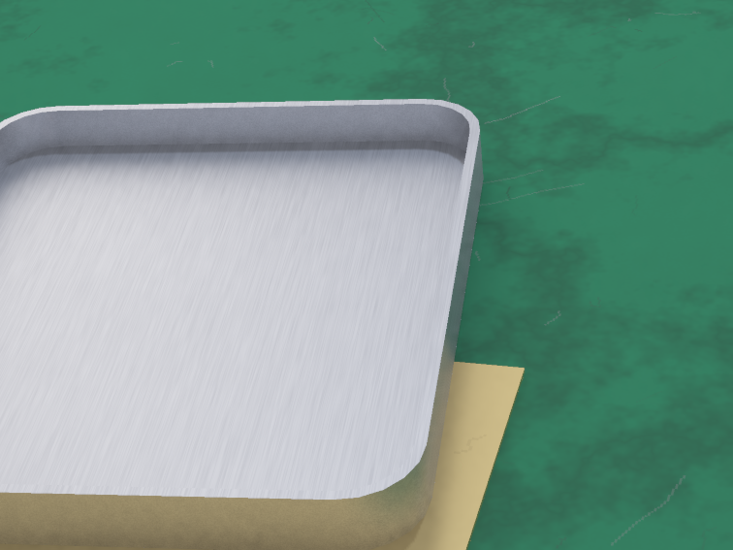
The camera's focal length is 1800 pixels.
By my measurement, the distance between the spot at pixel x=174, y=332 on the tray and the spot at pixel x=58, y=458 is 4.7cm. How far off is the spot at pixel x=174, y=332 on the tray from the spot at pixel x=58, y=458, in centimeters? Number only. 4.7
